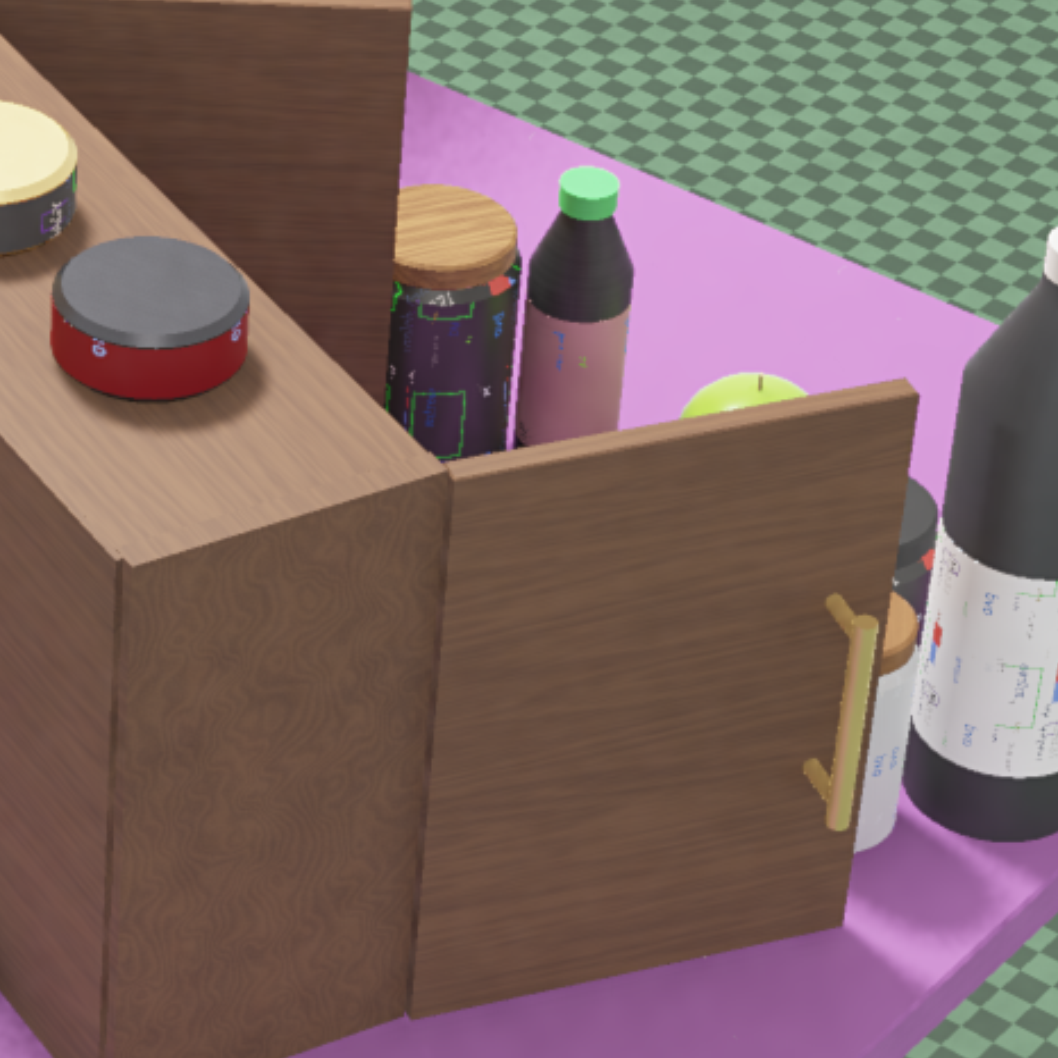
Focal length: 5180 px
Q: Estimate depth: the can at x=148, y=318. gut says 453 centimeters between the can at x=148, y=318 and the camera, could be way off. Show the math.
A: True size ≈ 8.4 cm
Opposite edges: (51, 320), (248, 320)
Apparent size = 248 − 51 = 197 px
Distance from the camera = focal length × true size ÷ apparent size = 5180 × 8.4 ÷ 197 = 220.9 cm
